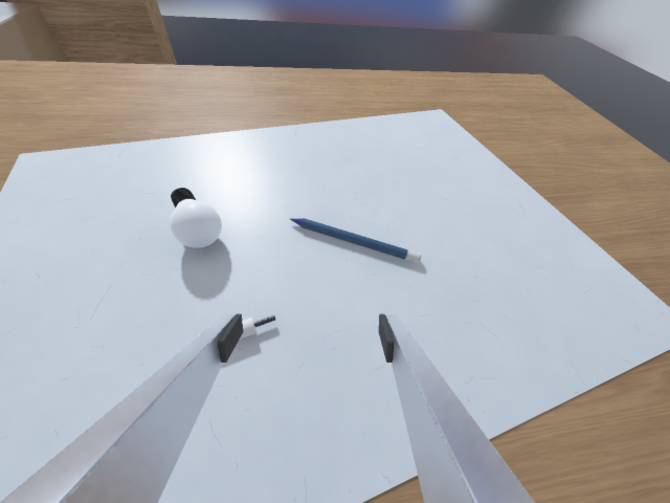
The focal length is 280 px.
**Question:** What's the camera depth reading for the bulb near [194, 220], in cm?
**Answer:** 20

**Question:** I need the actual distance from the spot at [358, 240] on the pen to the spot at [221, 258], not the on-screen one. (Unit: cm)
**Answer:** 10.9

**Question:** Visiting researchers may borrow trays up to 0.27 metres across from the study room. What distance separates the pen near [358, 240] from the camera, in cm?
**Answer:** 23.3

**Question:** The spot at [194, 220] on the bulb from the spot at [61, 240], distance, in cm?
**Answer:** 11.5

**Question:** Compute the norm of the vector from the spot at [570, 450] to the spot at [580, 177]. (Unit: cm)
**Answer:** 30.1

